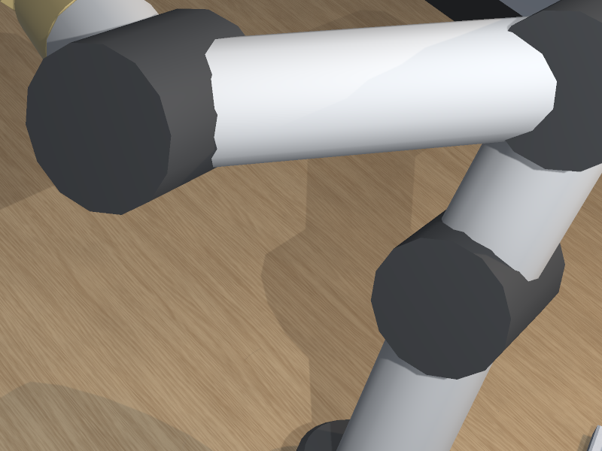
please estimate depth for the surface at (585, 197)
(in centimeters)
80.9 cm or so.
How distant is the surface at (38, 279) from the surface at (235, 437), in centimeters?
They're about 20.3 cm apart.
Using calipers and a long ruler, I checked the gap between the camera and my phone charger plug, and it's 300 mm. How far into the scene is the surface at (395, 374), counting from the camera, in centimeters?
Estimated at 87.1 cm.
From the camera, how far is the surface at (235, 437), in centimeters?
About 97.7 cm from the camera.
